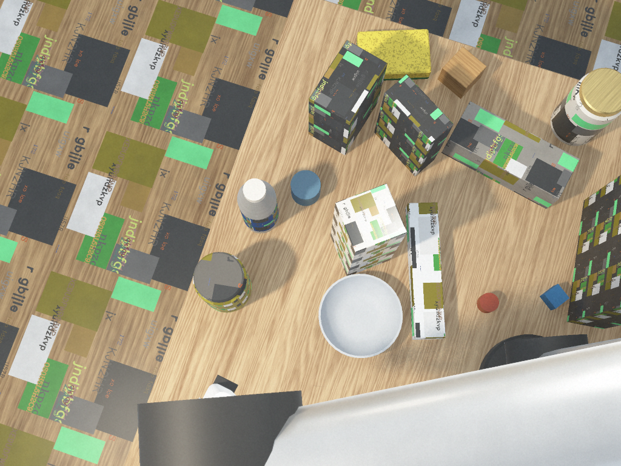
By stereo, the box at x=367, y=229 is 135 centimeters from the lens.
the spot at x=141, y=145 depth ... 271 centimeters.
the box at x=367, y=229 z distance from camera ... 135 centimeters.
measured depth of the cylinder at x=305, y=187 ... 160 centimeters.
